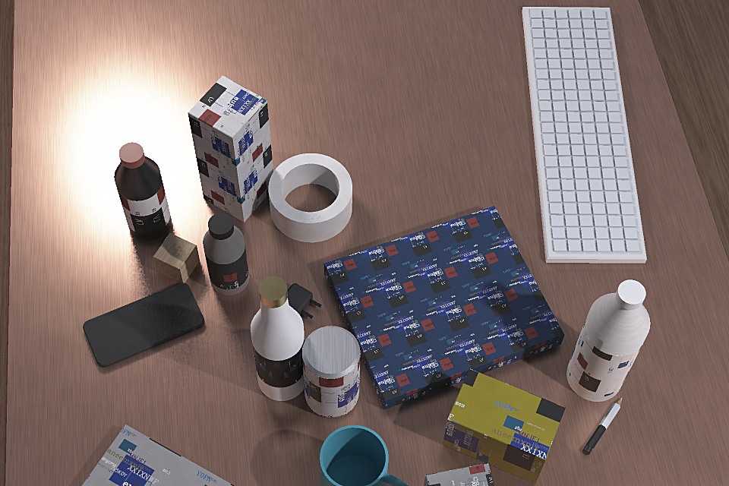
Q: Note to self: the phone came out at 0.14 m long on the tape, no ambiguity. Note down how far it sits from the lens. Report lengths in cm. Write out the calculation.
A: Actual size = 14.0 cm (from the question)
Edges: (90, 346), (196, 303)
Size in the image = sqrt((196 - 90)**2 + (346 - 303)**2) = 114 px
Focal length ~ 1170 px
Distance = focal length * actual size / size in the image = 1170 * 14.0 / 114 = 143.7 cm
